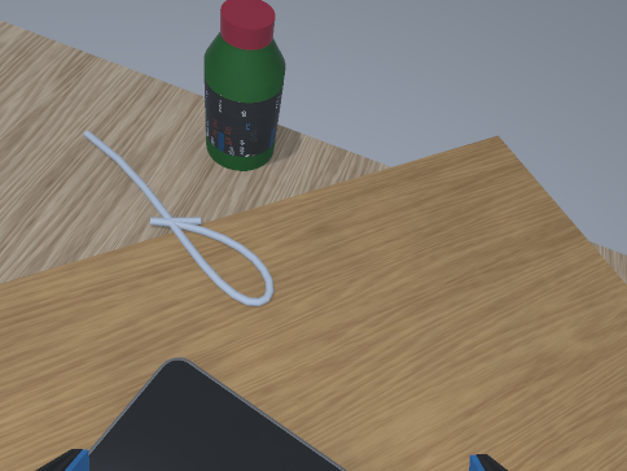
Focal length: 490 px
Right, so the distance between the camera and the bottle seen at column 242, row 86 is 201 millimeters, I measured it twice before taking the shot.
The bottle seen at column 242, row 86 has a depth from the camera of 201 millimeters.
